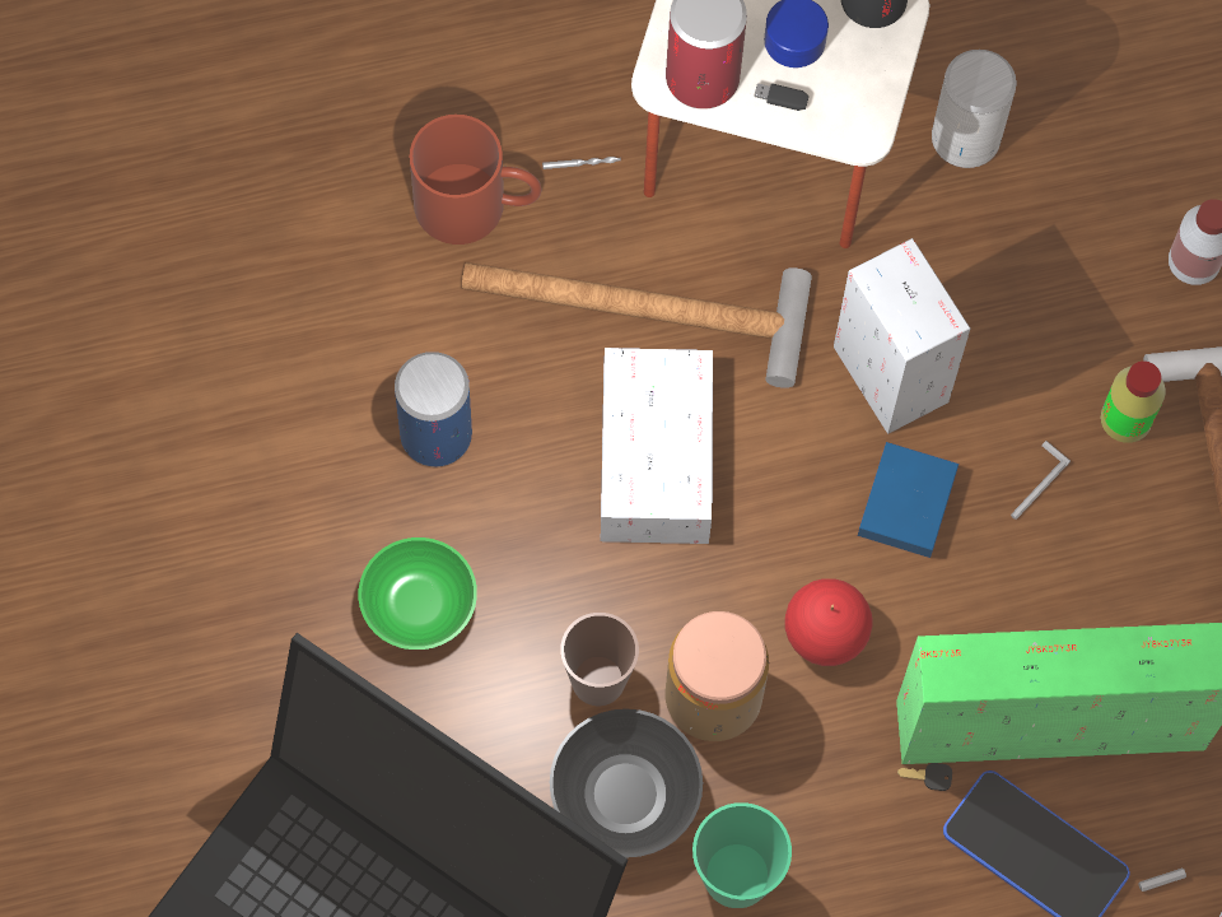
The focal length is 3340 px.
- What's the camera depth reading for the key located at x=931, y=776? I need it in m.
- About 2.95 m
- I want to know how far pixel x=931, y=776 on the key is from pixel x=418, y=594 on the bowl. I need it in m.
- About 0.49 m
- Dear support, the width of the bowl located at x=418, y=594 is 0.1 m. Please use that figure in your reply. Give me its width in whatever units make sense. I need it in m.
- 0.1 m
